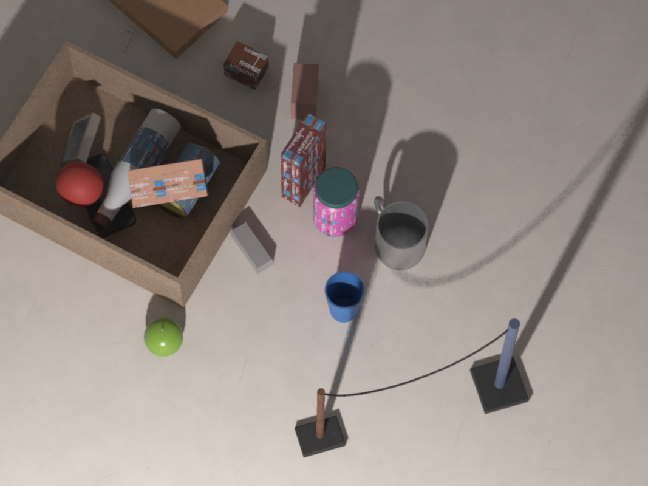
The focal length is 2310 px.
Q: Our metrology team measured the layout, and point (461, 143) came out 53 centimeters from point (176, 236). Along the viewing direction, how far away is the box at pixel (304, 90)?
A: 404 centimeters.
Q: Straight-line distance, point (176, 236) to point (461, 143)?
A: 53 centimeters.
